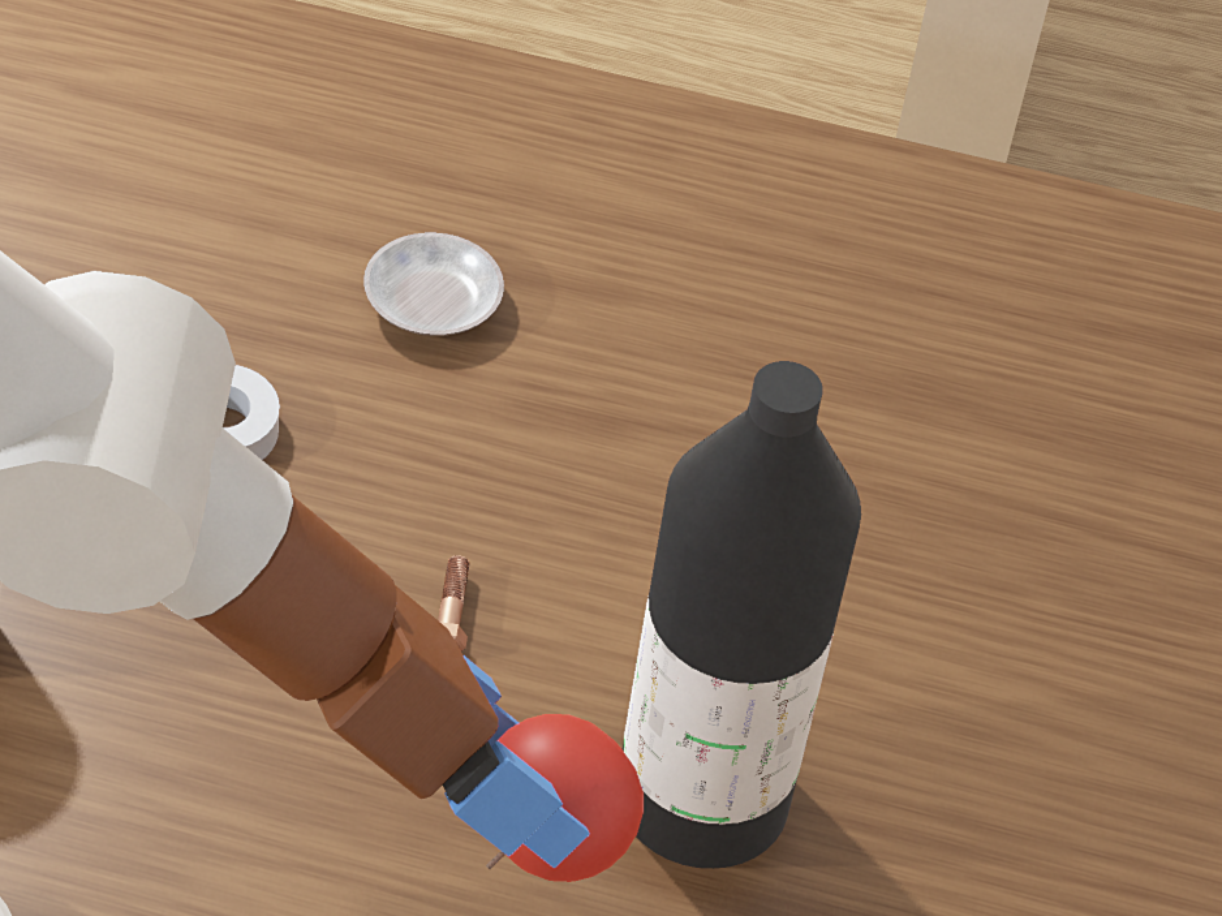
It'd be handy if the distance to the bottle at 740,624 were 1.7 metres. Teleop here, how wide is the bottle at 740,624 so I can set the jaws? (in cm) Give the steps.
Distance ≈ 142.7 cm
Edge pixels: (649, 591), (832, 636)
Apparent size = √((832 - 649)² + (636 - 591)²) = 188 px
Focal length ≈ 3110 px
Physical size = distance · apparent size / focal length = 142.7 · 188 / 3110 = 8.6 cm
